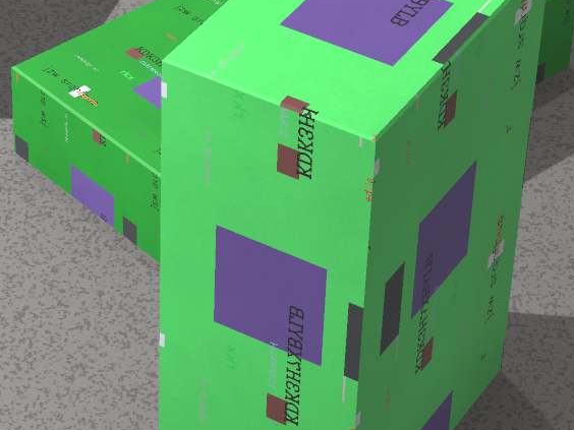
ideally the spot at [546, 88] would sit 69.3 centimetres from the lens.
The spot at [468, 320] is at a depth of 74.9 centimetres.
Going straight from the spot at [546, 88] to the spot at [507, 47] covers 21.9 centimetres.
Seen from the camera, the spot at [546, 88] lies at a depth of 91.1 centimetres.
